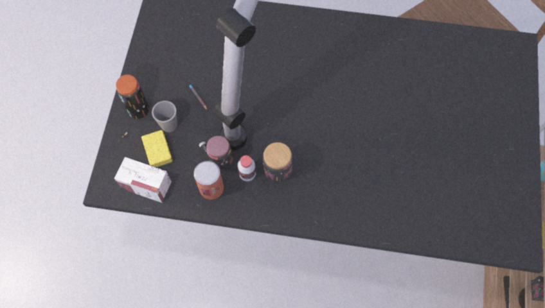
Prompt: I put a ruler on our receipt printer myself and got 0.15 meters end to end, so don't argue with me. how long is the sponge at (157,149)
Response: Roughly 0.1 meters.

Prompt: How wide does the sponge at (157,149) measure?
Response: Around 0.06 meters, I'd say.

